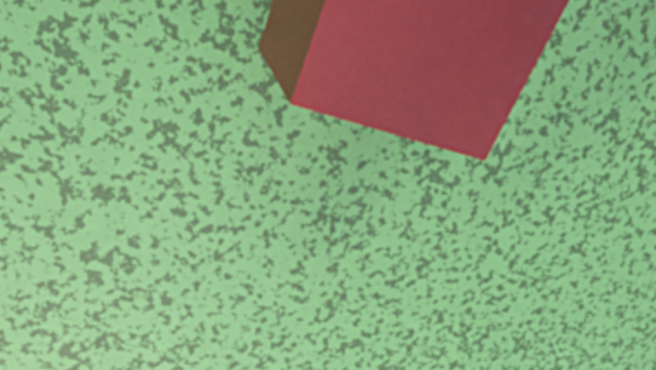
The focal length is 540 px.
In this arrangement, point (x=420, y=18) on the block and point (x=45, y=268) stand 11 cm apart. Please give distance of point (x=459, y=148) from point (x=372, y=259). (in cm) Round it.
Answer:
7 cm
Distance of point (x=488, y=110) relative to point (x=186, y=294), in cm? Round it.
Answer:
10 cm
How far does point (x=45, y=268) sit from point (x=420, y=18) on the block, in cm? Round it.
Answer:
11 cm
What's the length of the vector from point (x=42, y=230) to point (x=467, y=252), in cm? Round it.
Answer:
12 cm
